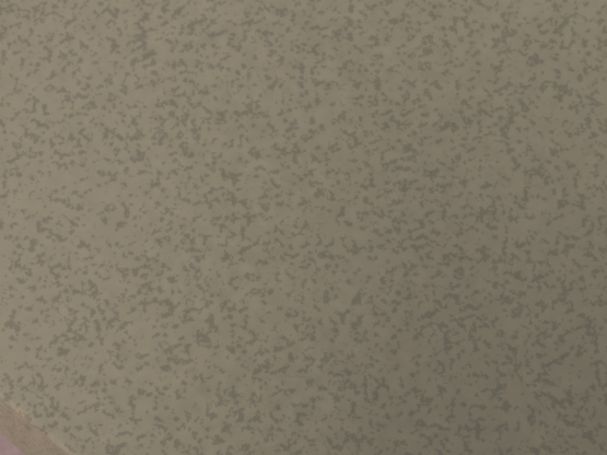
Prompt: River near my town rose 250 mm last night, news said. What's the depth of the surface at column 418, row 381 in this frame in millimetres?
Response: Around 259 mm

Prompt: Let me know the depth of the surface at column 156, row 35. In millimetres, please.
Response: Around 292 mm

